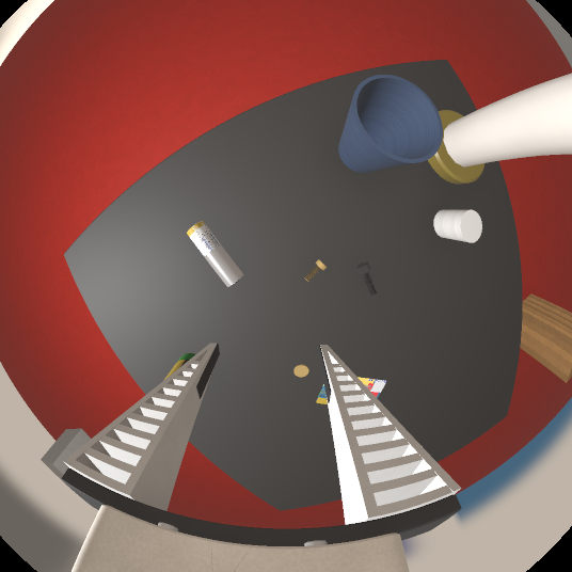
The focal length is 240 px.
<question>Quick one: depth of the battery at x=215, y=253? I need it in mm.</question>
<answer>approx. 219mm</answer>
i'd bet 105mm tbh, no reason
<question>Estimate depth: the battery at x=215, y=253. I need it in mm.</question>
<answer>approx. 219mm</answer>
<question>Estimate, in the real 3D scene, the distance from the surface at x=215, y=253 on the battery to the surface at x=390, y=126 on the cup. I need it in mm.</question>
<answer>approx. 206mm</answer>
